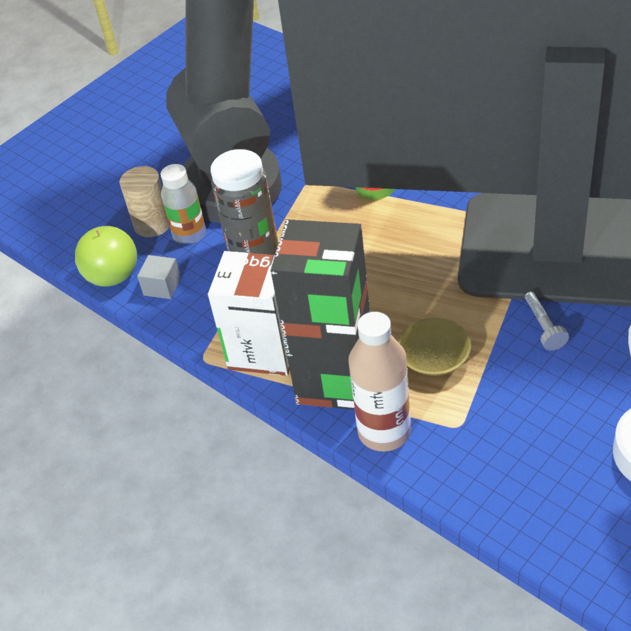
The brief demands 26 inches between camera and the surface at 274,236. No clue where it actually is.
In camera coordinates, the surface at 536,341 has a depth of 45 inches.
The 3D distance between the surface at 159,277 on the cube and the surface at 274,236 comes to 6 inches.
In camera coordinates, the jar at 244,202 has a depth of 47 inches.
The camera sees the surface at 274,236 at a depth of 50 inches.
